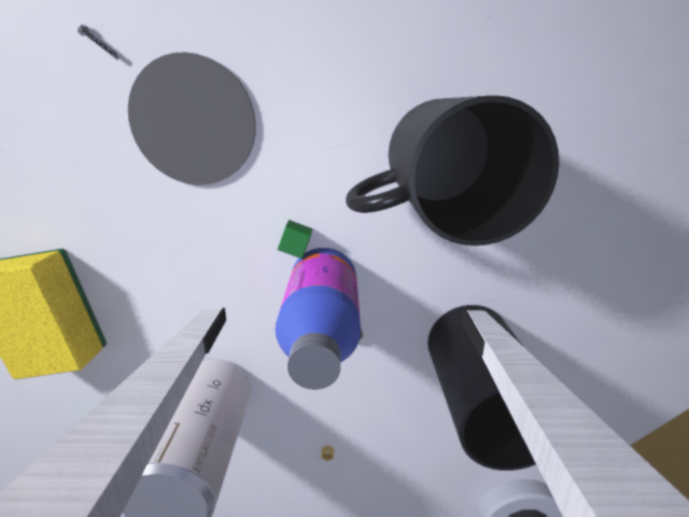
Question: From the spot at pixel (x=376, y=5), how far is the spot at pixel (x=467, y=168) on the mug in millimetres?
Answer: 129 mm or so.

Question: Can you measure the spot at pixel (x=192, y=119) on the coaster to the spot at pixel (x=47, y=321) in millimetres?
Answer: Roughly 193 mm in a straight line.

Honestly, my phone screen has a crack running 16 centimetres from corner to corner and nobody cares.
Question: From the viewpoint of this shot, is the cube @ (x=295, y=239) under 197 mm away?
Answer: No

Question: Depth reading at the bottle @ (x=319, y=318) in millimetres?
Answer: Maybe 239 mm.

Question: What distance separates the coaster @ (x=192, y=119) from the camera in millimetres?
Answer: I'd estimate 291 mm.

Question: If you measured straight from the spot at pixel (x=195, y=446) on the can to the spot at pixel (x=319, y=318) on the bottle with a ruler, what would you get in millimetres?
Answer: About 135 mm, straight-line.

